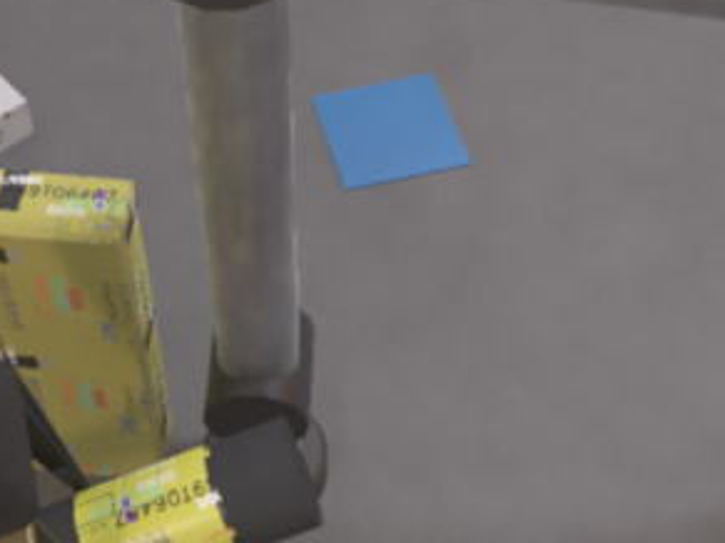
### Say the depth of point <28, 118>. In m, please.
1.142

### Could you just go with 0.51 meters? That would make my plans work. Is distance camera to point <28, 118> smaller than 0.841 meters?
No.

